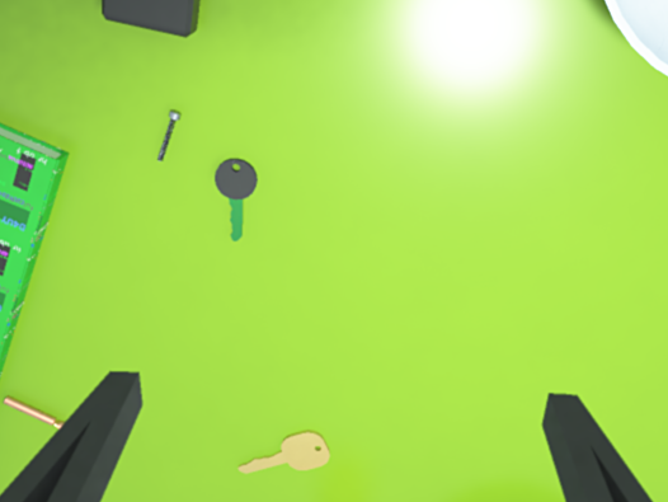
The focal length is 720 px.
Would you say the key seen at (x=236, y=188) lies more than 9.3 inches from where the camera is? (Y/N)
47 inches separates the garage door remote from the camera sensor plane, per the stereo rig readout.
Y
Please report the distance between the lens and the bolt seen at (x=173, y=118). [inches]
13.4 inches
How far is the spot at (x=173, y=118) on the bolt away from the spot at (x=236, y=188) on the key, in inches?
1.7 inches
